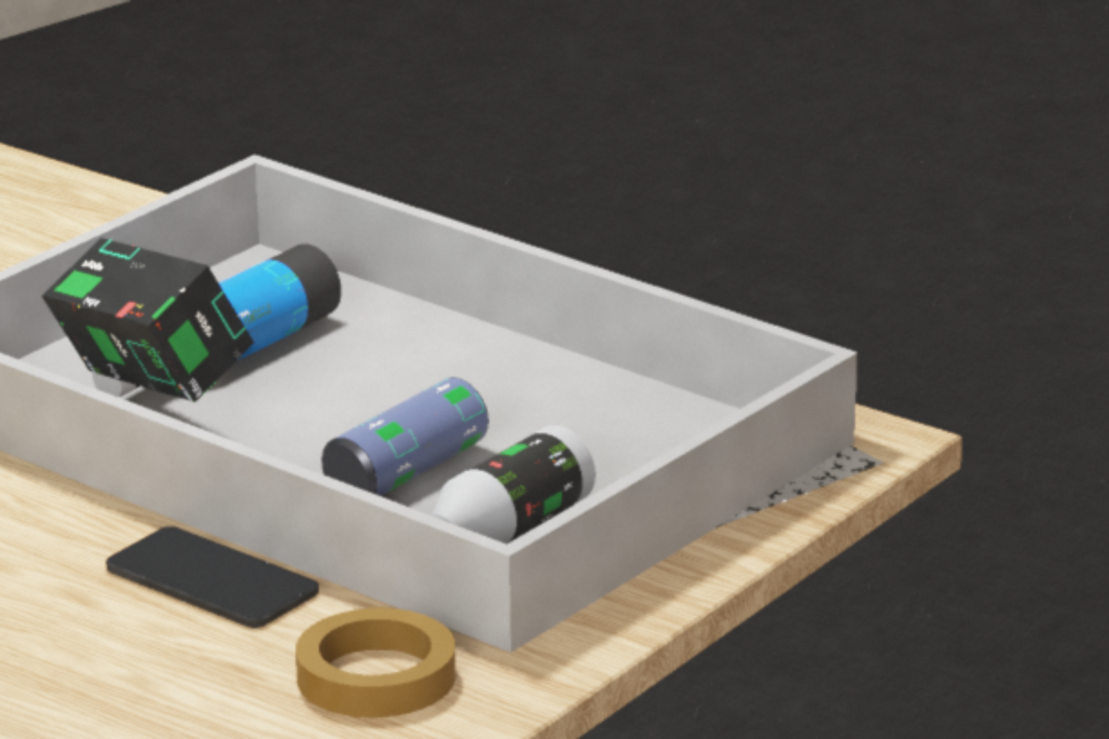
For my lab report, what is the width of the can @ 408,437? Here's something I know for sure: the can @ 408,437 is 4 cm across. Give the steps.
True size ≈ 4.0 cm (your figure)
No estimate is needed, so the answer is 4.0 cm.
